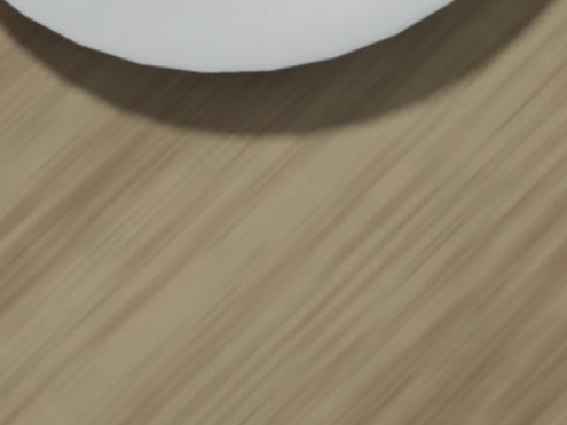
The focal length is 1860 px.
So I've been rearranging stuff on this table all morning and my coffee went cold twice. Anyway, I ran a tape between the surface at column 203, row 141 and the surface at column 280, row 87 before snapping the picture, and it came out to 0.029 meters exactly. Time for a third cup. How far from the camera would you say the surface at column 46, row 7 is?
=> ~0.58 meters
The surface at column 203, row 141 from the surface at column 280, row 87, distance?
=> 0.029 meters
